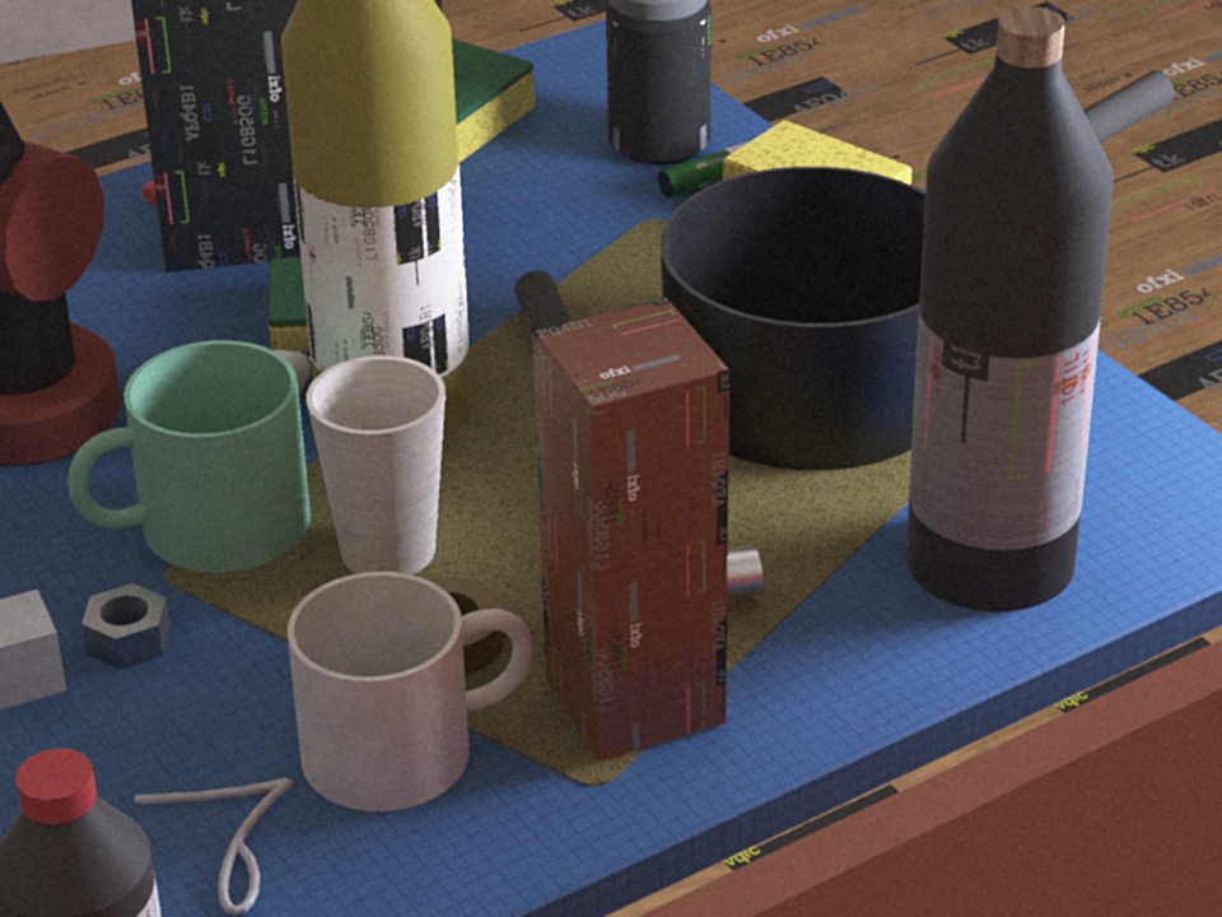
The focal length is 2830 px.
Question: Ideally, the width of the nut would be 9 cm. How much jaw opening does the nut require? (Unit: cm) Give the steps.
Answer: Distance from the camera ≈ 141.6 cm
Endpoints: (84, 633), (168, 619)
Apparent size = √((168 − 84)² + (633 − 619)²) = 85 px
Real size = distance from the camera × apparent size ÷ focal length = 141.6 × 85 ÷ 2830 = 4.3 cm
